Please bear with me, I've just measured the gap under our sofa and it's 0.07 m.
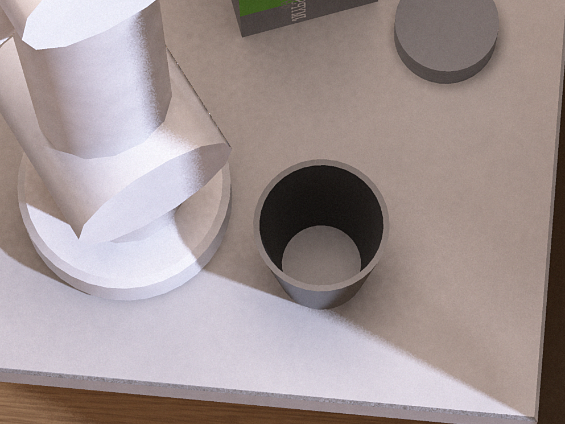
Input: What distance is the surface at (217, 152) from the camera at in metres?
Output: 1.34
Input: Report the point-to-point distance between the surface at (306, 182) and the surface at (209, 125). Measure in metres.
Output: 0.12
